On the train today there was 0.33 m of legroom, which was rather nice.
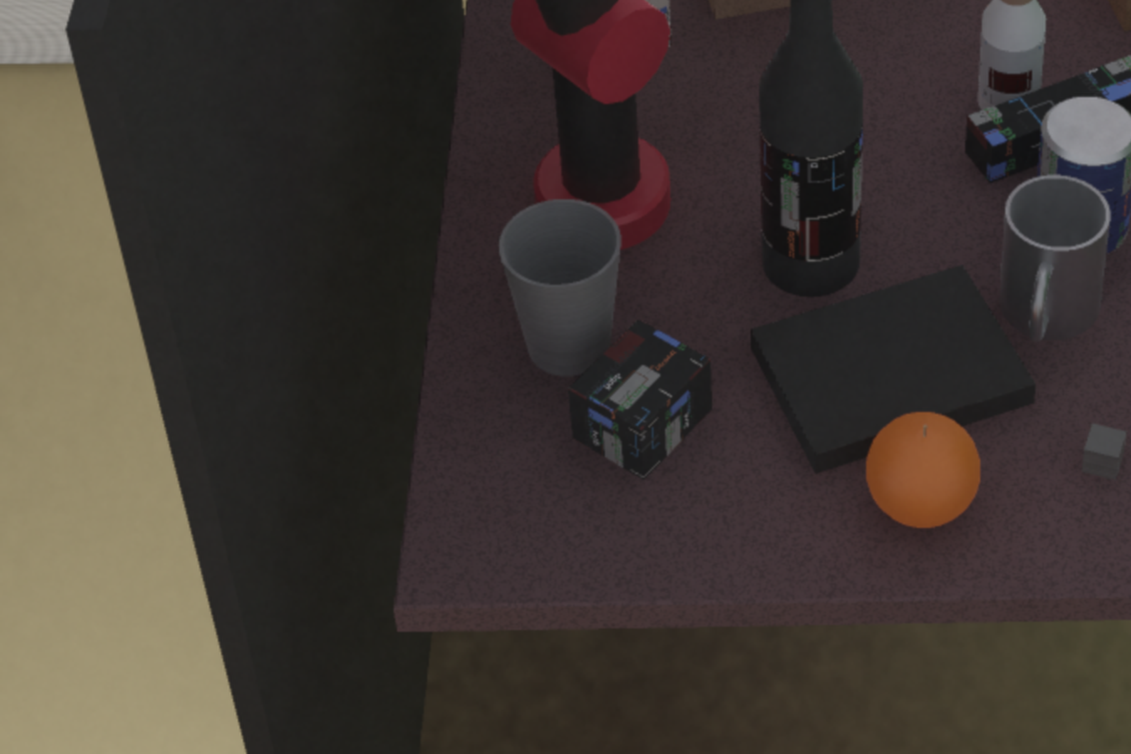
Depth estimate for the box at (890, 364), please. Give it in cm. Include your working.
True span ≈ 17.8 cm
Opposite edges: (779, 402), (1002, 330)
Span in pixels = √((1002 − 779)² + (402 − 330)²) = 234 px
Focal length ≈ 2670 px
Distance from the camera = focal length × true span / span in pixels = 2670 × 17.8 / 234 = 203.1 cm
